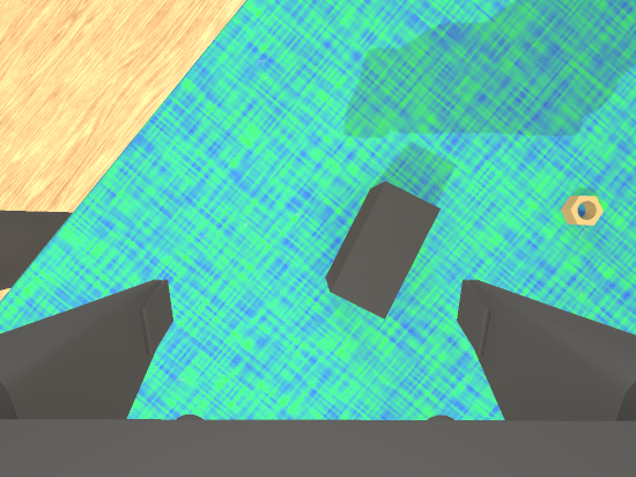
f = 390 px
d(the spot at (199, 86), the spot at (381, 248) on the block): 164 millimeters.
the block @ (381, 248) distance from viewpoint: 213 millimeters.
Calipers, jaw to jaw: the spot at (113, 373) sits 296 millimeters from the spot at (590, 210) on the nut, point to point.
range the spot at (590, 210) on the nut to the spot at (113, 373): 296 millimeters.
